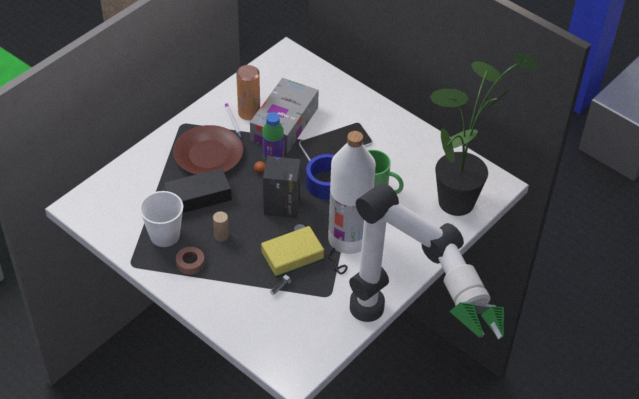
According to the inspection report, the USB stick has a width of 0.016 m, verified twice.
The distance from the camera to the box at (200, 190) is 2.51 m.
